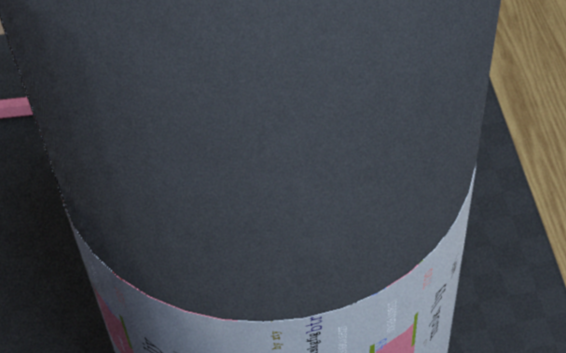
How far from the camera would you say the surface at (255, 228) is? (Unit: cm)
20.8

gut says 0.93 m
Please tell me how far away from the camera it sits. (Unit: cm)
20.8

